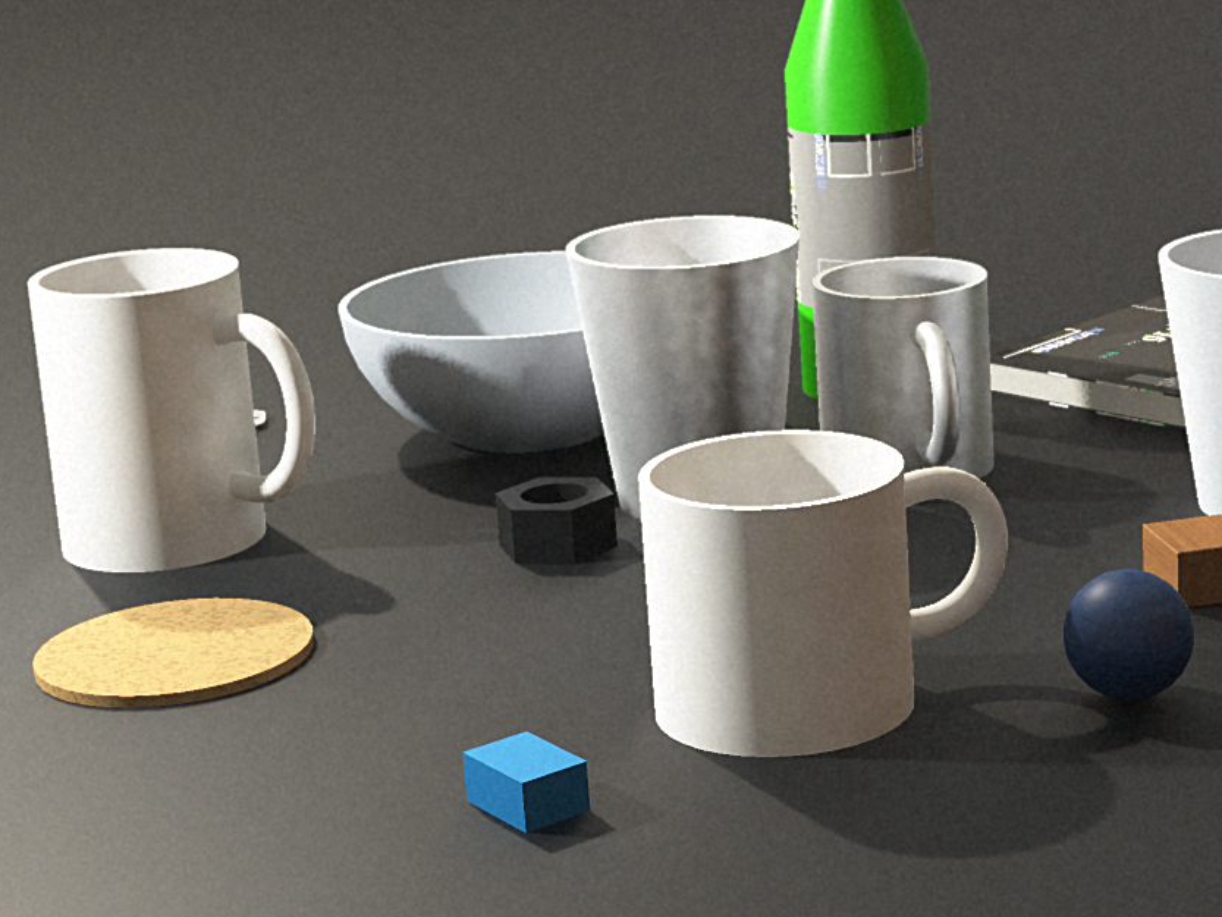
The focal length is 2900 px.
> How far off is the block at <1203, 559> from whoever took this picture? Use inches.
Roughly 37.7 in
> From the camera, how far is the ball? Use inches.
Roughly 34 in
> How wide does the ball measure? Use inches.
Roughly 1.5 in
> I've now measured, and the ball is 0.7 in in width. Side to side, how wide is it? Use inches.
0.7 in
